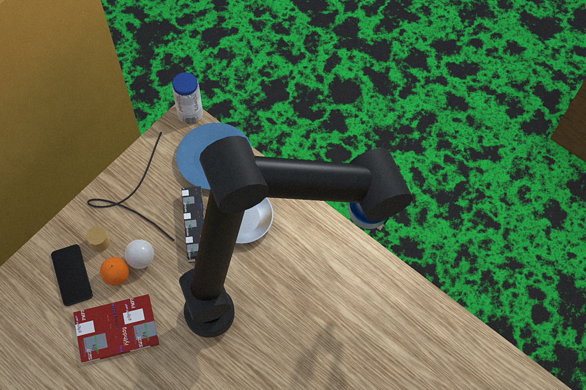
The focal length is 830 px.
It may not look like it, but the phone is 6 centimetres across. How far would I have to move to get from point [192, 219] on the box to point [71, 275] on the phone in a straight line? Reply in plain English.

The direct distance between point [192, 219] on the box and point [71, 275] on the phone works out to 27 centimetres.

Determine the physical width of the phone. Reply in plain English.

The width across the phone works out to 6 centimetres.

